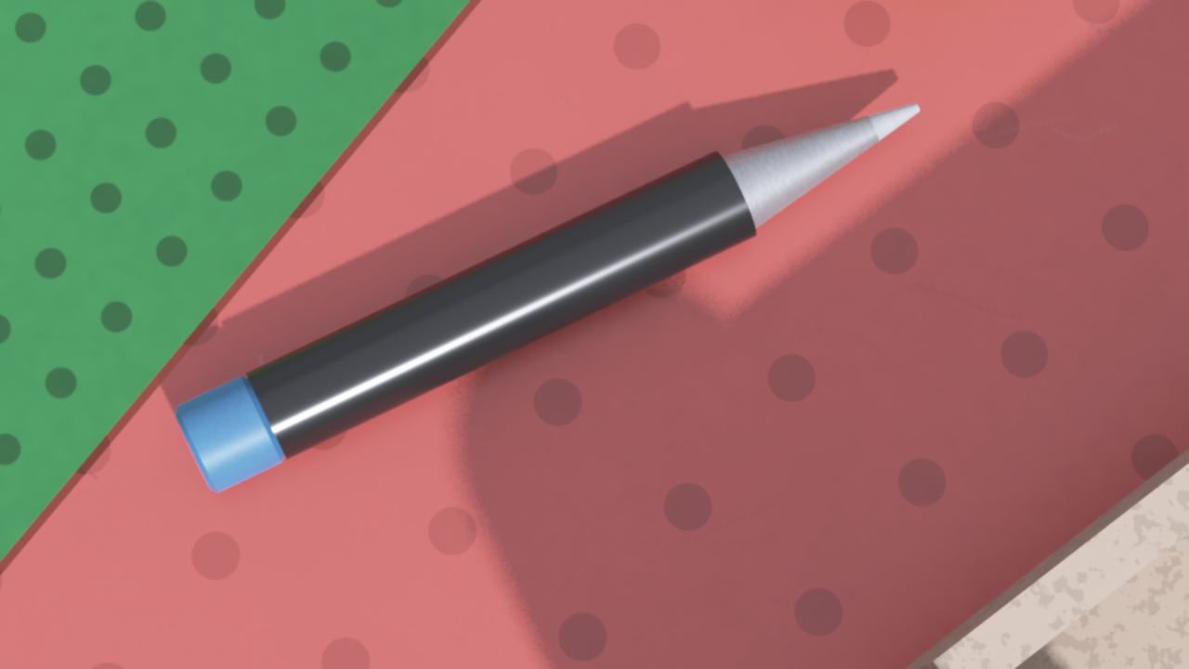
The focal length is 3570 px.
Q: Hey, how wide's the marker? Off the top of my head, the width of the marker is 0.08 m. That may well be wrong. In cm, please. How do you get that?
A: Depth ≈ 63.2 cm
Opposite edges: (534, 236), (575, 322)
Size in pixels = sqrt((575 - 534)^2 + (322 - 236)^2) = 95 px
Actual size = depth * size in pixels / focal length = 63.2 * 95 / 3570 = 1.7 cm
